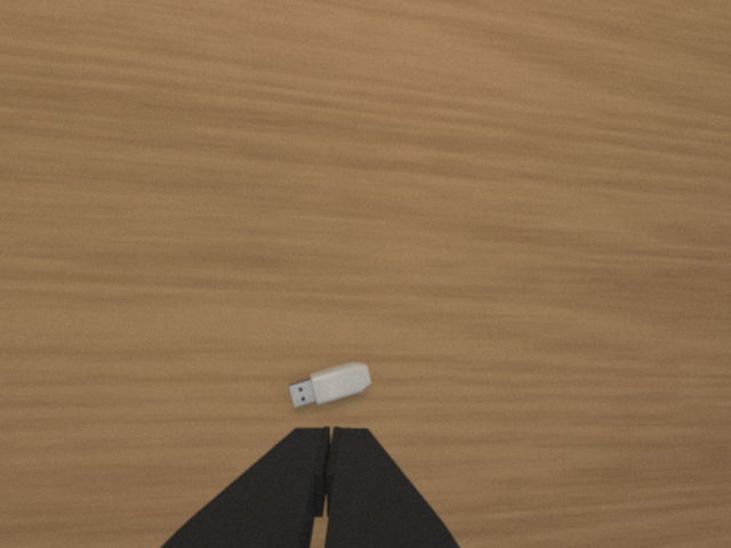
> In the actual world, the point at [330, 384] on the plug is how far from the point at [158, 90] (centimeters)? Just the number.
17.1
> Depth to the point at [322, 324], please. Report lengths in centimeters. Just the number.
23.5
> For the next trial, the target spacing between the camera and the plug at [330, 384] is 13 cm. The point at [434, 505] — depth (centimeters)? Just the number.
25.4
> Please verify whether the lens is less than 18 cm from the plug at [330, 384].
No.
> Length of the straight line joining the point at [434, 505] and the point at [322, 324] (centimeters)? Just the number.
12.6
